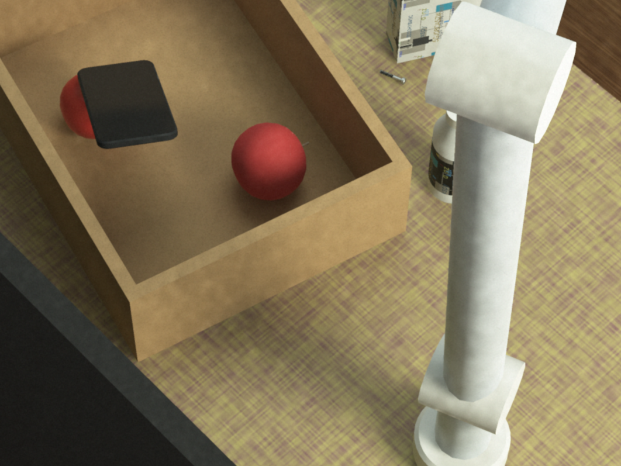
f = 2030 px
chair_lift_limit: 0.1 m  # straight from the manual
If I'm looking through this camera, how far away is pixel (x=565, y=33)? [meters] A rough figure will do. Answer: about 2.7 m
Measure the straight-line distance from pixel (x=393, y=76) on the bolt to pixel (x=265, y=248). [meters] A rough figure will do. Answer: about 0.3 m
